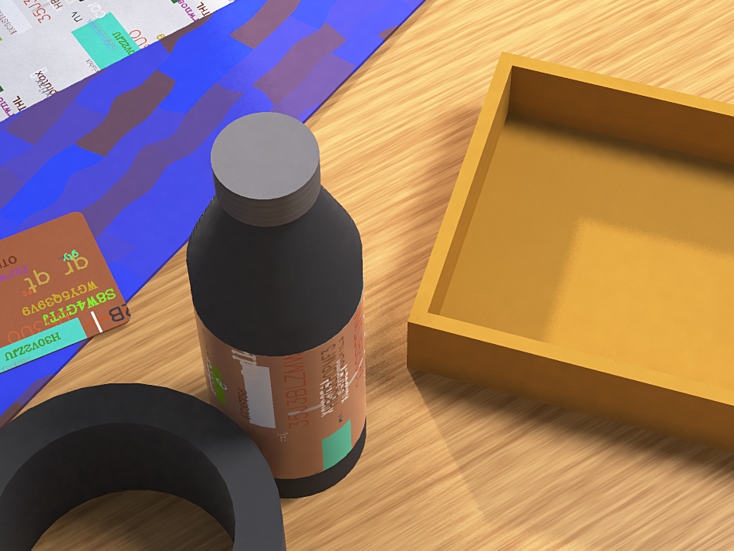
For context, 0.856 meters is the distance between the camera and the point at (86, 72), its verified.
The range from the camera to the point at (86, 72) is 0.856 meters.
